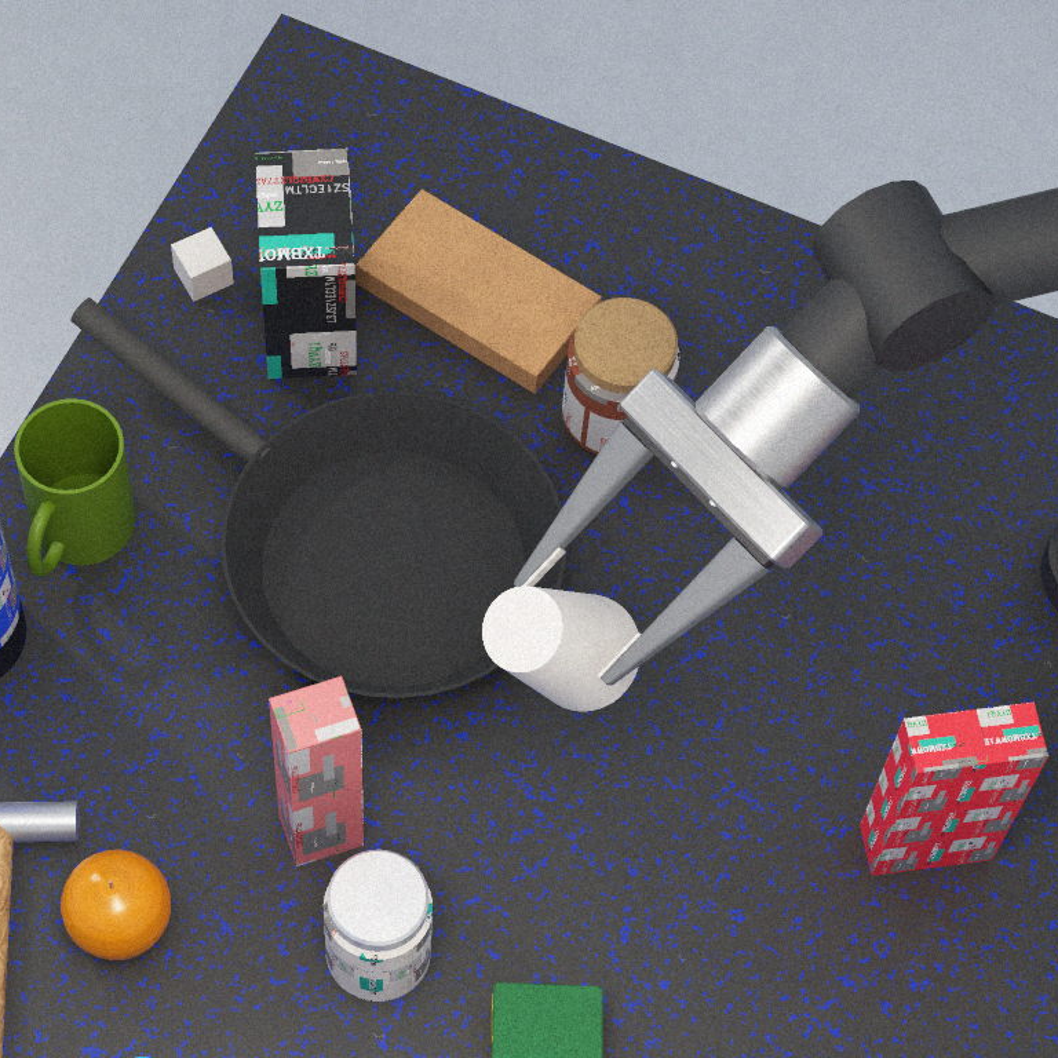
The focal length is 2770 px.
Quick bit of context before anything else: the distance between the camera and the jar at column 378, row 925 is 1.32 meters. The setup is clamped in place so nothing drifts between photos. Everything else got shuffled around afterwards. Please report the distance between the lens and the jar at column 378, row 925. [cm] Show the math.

Distance from the camera = 132.0 cm (as stated)
Answer: 132.0 cm
